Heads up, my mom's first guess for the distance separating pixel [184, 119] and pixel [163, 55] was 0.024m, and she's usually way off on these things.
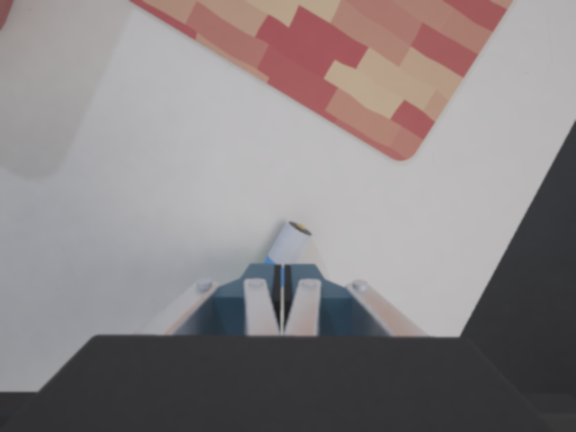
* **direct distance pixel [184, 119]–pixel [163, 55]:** 0.029m
